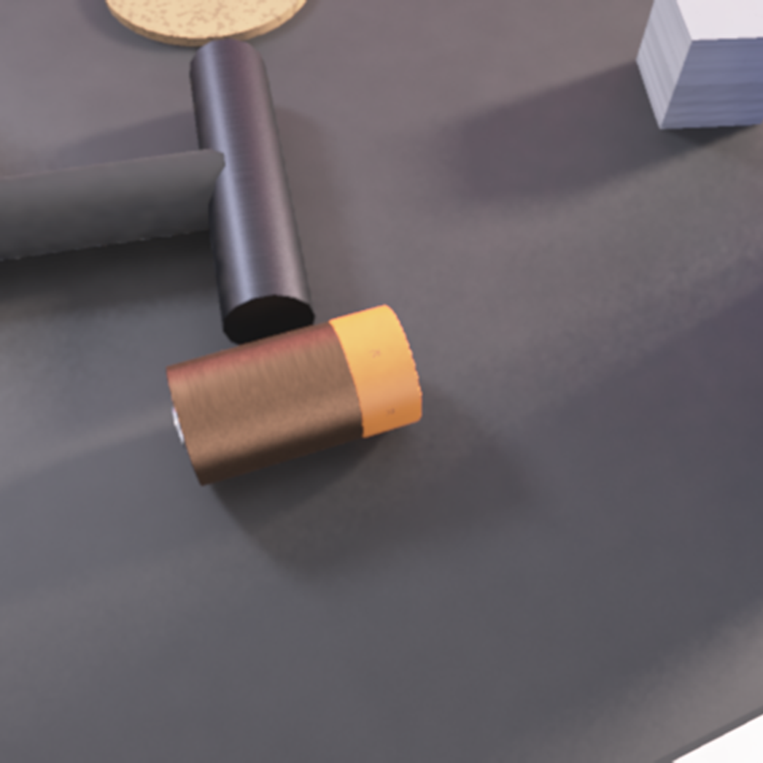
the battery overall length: 61 mm
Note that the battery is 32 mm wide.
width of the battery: 32 mm
